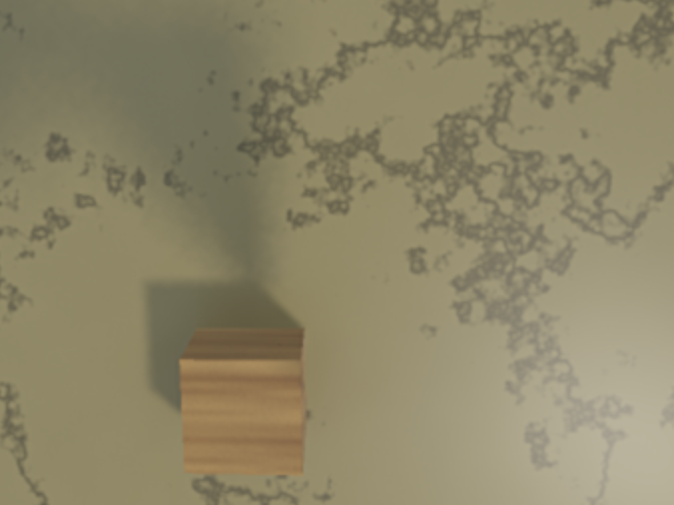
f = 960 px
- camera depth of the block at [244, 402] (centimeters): 22
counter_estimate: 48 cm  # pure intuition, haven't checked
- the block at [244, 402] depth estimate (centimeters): 22
